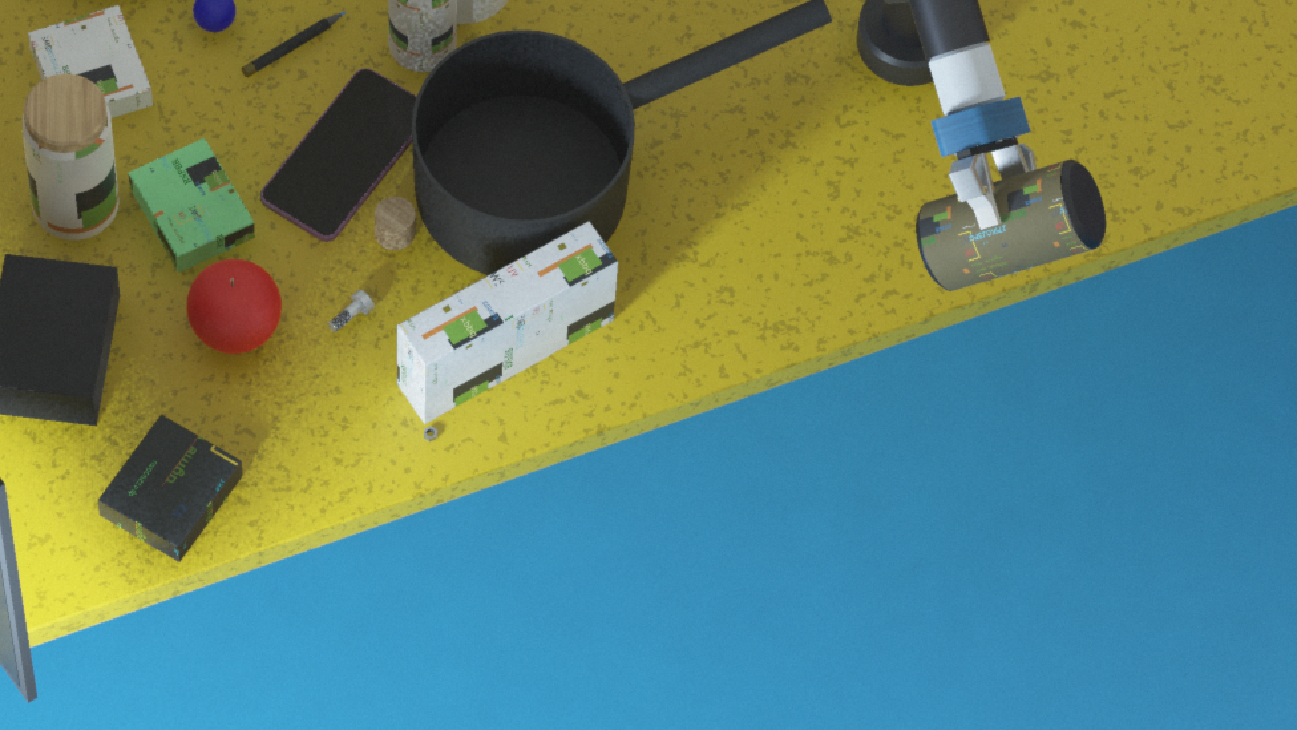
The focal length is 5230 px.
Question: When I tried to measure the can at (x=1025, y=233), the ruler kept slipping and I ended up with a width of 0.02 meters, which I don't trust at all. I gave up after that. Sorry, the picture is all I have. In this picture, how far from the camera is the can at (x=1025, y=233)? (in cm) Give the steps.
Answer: Physical size: about 6.5 cm
Edge pixels: (997, 181), (1023, 268)
Size in pixels = sqrt((1023 - 997)^2 + (268 - 181)^2) = 91 px
Depth = focal length * physical size / size in pixels = 5230 * 6.5 / 91 = 373.6 cm
